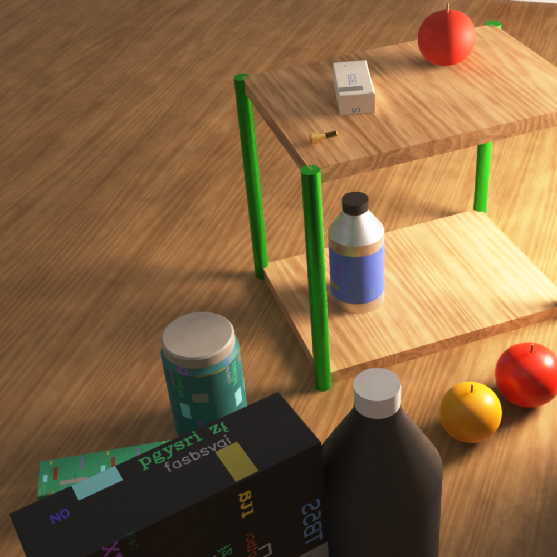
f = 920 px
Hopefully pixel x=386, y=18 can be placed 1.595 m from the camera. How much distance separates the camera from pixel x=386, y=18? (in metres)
1.849
